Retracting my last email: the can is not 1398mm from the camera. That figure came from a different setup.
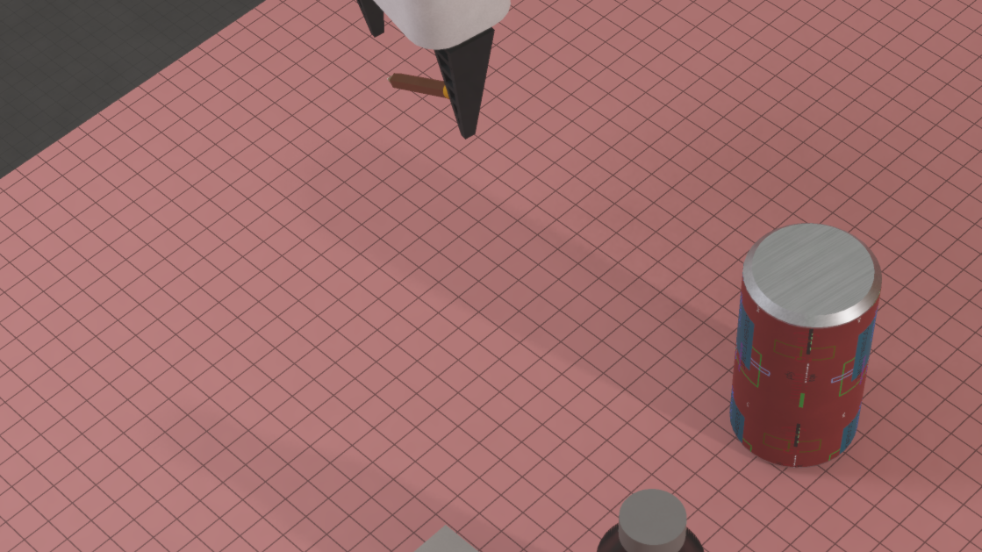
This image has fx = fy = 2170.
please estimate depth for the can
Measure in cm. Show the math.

Actual span ≈ 6.4 cm
Opposite edges: (737, 338), (869, 352)
Span in the image = sqrt((869 - 737)^2 + (352 - 338)^2) = 133 px
Depth = focal length * actual span / span in the image = 2170 * 6.4 / 133 = 104.4 cm
